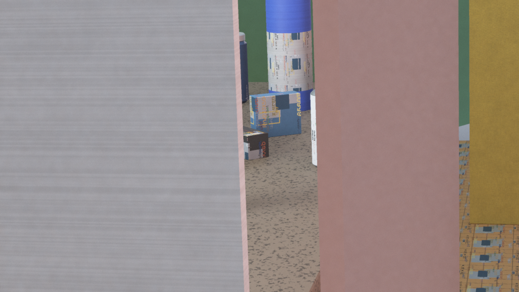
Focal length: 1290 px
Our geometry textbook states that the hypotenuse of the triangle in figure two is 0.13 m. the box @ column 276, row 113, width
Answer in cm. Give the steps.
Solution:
Distance from the camera ≈ 230.5 cm
Edges: (250, 115), (300, 113)
Size in pixels = √((300 − 250)² + (115 − 113)²) = 50 px
Physical size = distance from the camera × size in pixels ÷ focal length = 230.5 × 50 ÷ 1290 = 8.9 cm
